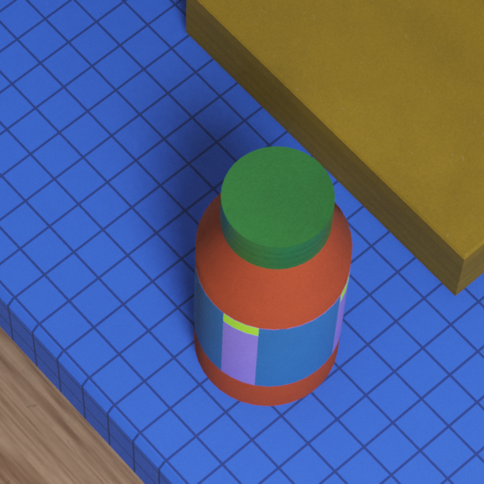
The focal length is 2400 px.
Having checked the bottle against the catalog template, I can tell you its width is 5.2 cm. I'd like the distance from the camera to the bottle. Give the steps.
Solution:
Real size ≈ 5.2 cm (as stated)
Edges: (195, 273), (348, 279)
Apparent size = √((348 - 195)² + (279 - 273)²) = 153 px
Depth = focal length × real size / apparent size = 2400 × 5.2 / 153 = 81.6 cm
